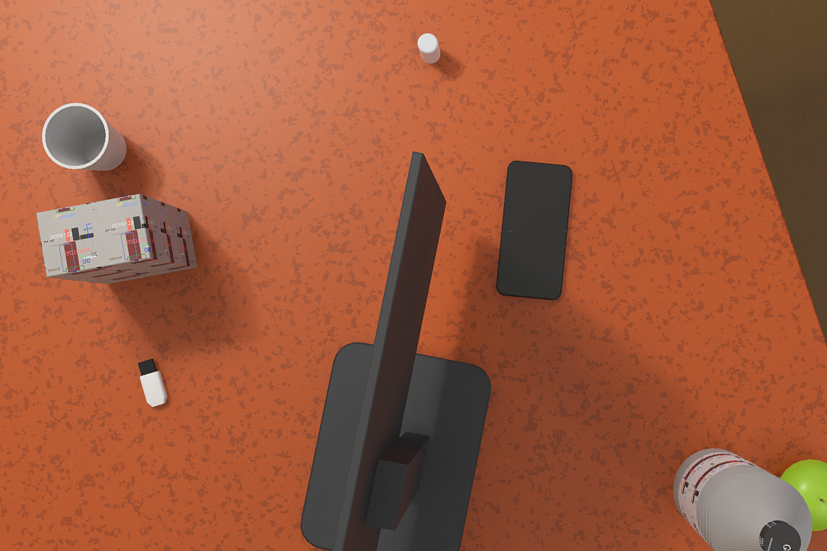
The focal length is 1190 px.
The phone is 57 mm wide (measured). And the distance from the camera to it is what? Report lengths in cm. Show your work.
Physical span ≈ 5.7 cm (given)
Opposite edges: (502, 227), (566, 233)
Span in the image = √((566 − 502)² + (233 − 227)²) = 64 px
Distance from the camera = focal length × physical span ÷ span in the image = 1190 × 5.7 ÷ 64 = 106.0 cm
